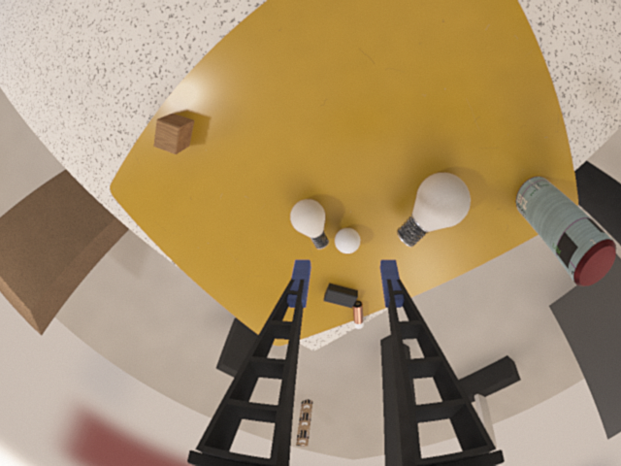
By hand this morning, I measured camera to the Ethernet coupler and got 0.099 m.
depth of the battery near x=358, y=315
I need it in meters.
0.377 m, roughly.

